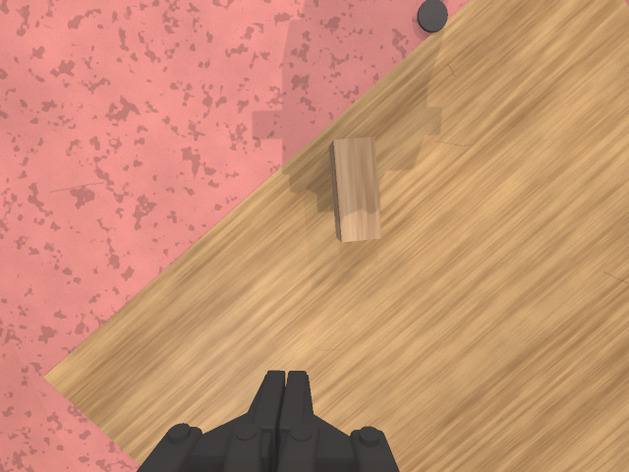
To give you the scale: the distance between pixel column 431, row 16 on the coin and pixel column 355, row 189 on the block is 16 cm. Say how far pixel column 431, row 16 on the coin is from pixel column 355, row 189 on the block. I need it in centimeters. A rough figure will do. 16
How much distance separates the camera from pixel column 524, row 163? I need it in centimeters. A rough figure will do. 29
